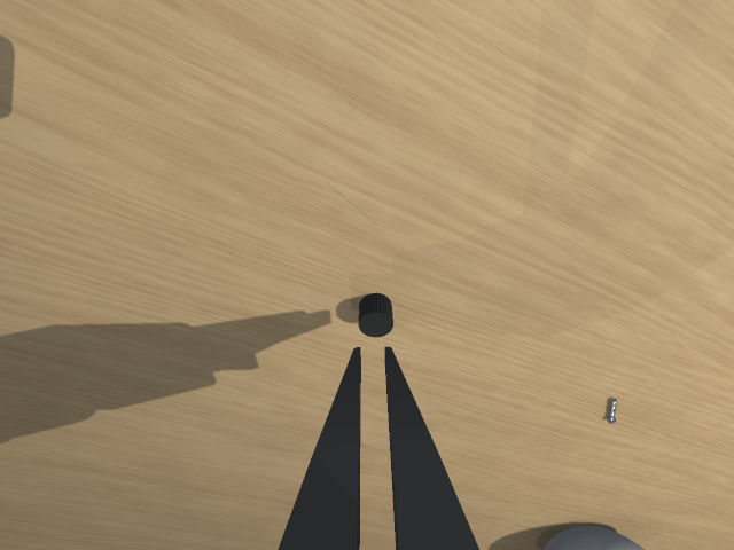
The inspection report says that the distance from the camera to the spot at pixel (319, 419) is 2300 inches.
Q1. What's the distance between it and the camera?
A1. Roughly 9.7 inches. The 2300 inches figure must have the wrong number or unit.

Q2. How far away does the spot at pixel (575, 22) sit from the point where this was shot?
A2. 4.4 inches

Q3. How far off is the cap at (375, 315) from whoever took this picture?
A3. 6.6 inches

